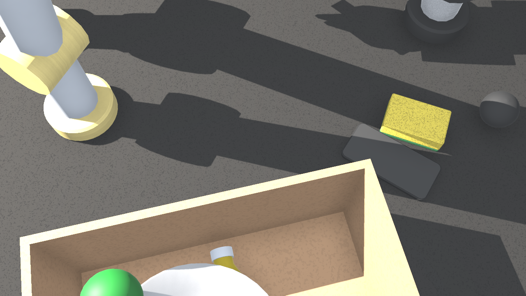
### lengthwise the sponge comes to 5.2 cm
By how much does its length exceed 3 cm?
2.2 cm.

